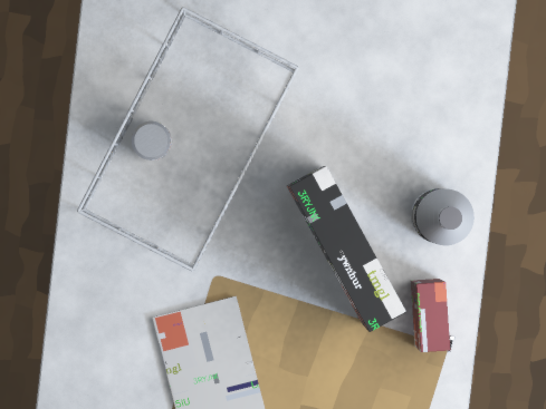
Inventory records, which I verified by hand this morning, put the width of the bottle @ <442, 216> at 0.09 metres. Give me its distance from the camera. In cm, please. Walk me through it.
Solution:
Physical size ≈ 9.0 cm (from the question)
Edge pixels: (411, 216), (473, 216)
Apparent size = 473 − 411 = 62 px
Focal length ≈ 3660 px
Distance from the camera = focal length × physical size / apparent size = 3660 × 9.0 / 62 = 531.3 cm
